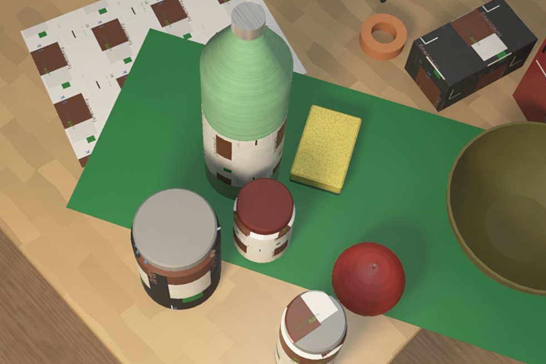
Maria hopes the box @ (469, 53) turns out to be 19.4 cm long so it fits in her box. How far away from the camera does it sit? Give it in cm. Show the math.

Actual span ≈ 14.4 cm
Edges: (415, 82), (524, 23)
Span in the image = √((524 - 415)² + (82 - 23)²) = 124 px
Focal length ≈ 900 px
Distance = focal length × actual span / span in the image = 900 × 14.4 / 124 = 104.5 cm
